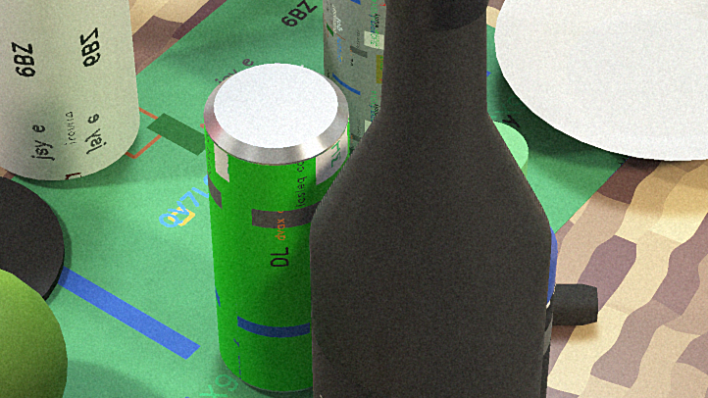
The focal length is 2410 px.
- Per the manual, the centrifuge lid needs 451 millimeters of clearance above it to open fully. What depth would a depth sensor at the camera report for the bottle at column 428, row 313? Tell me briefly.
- About 728 millimeters.
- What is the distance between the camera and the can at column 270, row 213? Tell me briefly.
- 877 millimeters.
